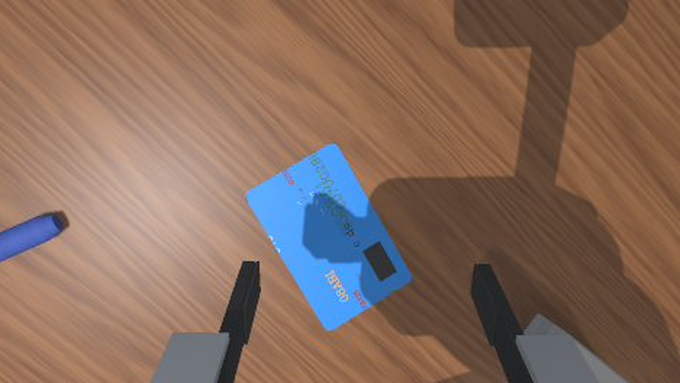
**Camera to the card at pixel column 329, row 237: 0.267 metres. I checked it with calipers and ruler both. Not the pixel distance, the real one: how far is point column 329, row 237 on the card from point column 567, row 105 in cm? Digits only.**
15

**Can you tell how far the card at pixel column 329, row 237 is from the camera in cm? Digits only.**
26.7

